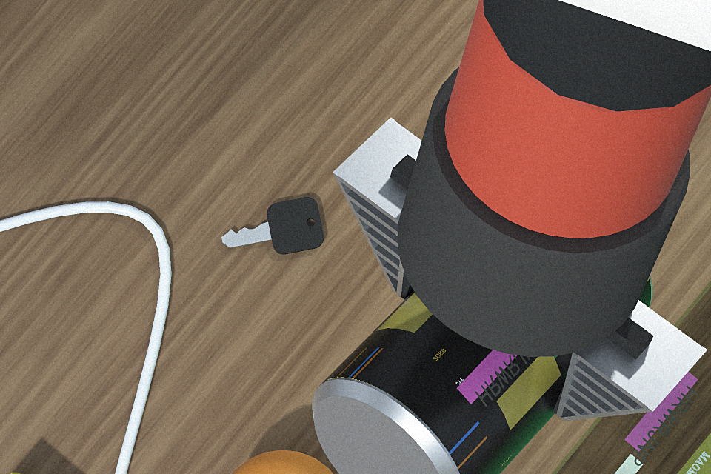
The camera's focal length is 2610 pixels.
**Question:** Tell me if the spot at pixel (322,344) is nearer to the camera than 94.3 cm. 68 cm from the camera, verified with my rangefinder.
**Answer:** yes

